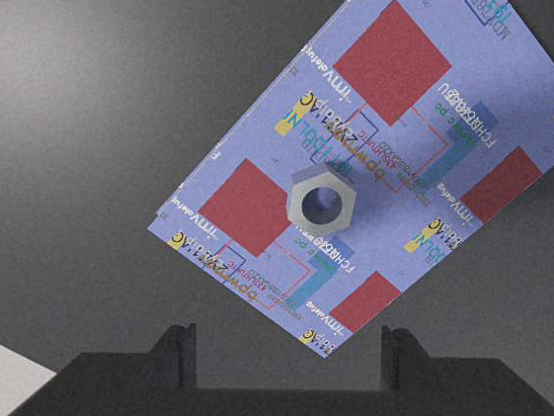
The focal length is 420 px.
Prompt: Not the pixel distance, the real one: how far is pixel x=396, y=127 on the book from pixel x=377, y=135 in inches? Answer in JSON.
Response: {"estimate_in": 0.4}

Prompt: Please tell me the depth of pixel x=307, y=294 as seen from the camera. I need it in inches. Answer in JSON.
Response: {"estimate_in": 10}

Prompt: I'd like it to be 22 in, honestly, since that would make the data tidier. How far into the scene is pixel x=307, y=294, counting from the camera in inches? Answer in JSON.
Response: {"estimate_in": 10}

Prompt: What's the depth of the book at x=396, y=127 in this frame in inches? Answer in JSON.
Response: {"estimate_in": 8.5}

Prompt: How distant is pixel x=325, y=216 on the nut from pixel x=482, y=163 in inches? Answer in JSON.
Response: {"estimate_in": 3.5}

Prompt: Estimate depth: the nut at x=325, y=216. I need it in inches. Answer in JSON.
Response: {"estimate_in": 8.8}

